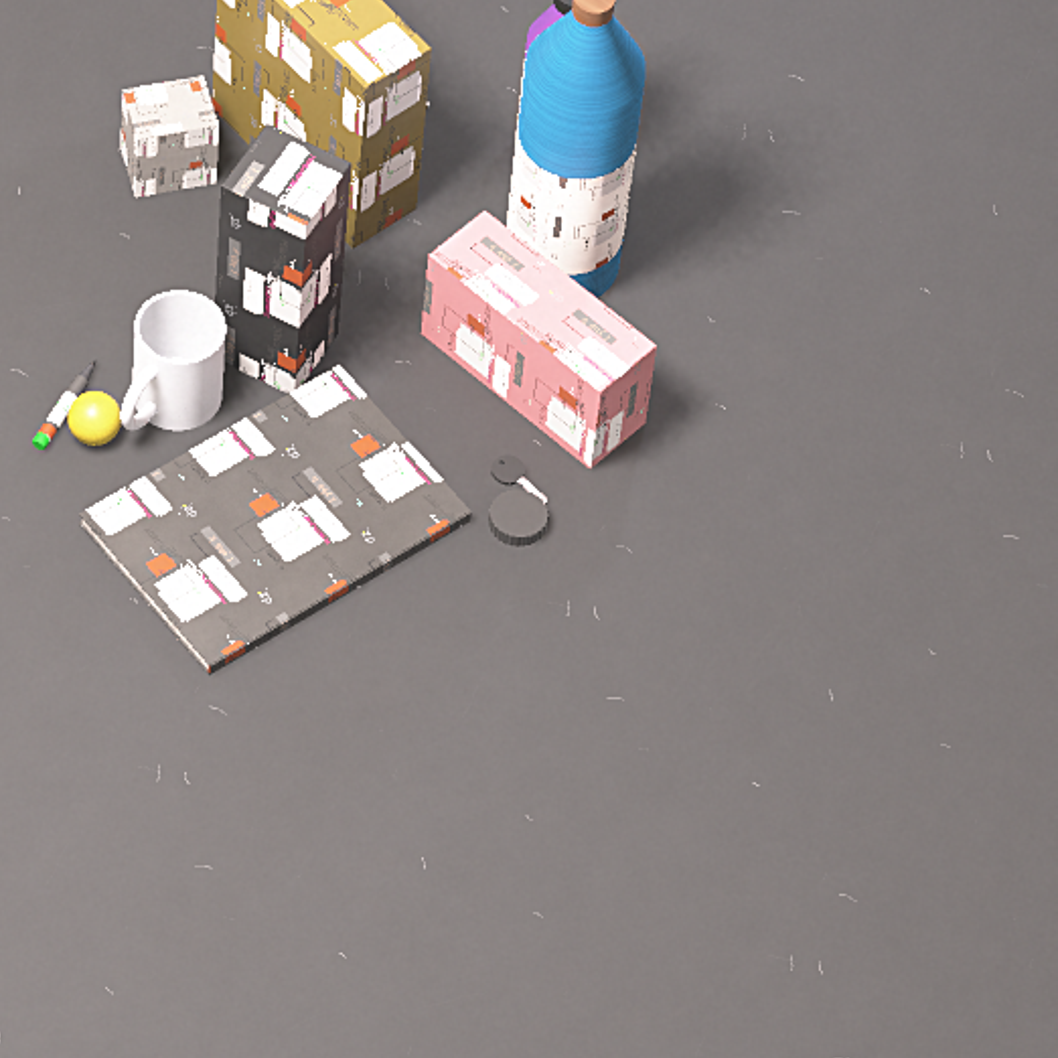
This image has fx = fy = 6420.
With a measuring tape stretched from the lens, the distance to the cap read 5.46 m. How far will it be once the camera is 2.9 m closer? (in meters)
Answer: It works out to 2.56 m.
